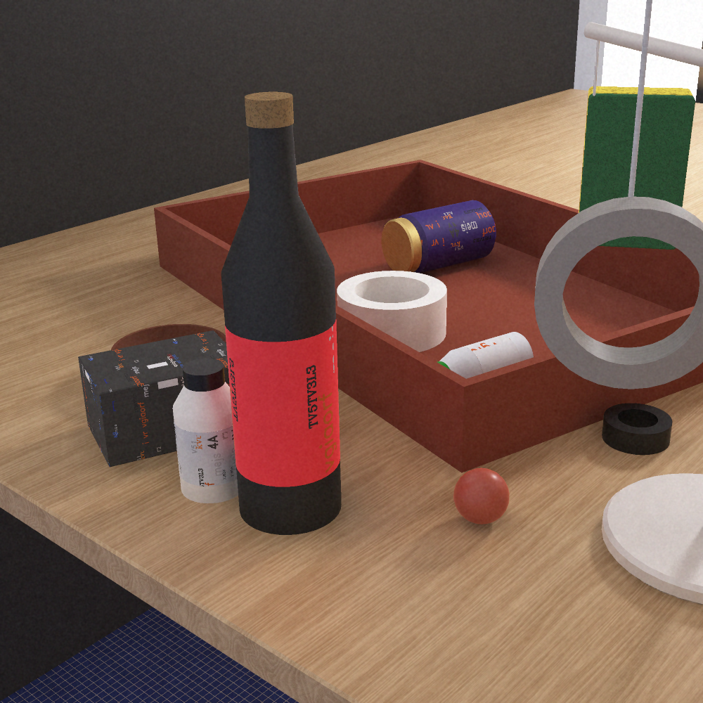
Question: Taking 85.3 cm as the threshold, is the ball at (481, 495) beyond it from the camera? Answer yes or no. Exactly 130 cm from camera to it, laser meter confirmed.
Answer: yes

